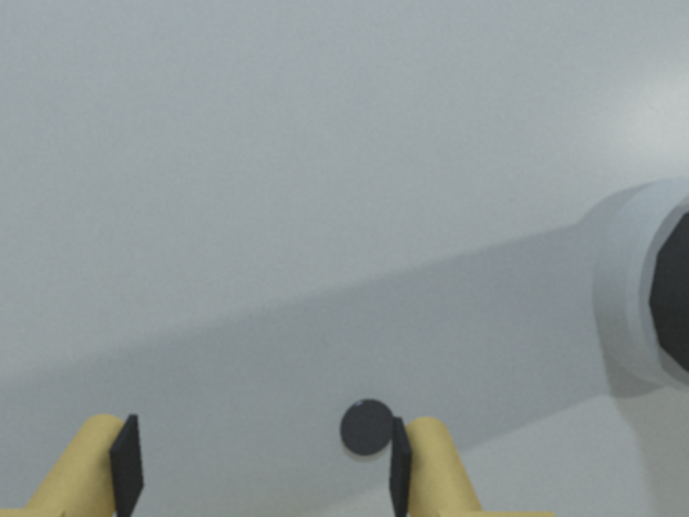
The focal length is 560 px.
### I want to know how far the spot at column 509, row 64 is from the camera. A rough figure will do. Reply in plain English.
About 21 centimeters.

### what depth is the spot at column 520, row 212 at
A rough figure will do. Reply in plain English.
Depth: 22 centimeters.

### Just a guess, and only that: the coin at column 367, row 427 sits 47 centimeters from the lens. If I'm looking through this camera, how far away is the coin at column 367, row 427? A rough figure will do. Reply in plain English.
Looks like 20 centimeters.

